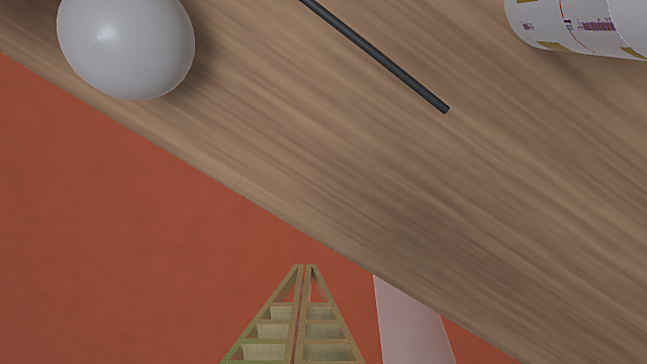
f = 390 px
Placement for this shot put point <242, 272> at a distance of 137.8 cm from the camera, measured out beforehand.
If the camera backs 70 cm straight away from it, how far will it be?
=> 207.8 cm
